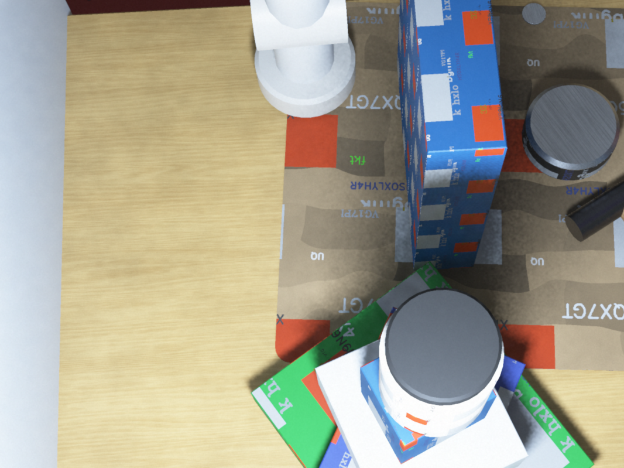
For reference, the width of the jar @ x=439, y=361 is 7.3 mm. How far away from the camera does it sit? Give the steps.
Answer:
7.3 mm can't be right, so I'll go by the picture.
Actual size ≈ 7.3 cm
Edges: (382, 333), (492, 389)
Size in the image = √((492 - 382)² + (389 - 333)²) = 123 px
Focal length ≈ 1170 px
Distance = focal length · actual size / size in the image = 1170 · 7.3 / 123 = 69.4 cm
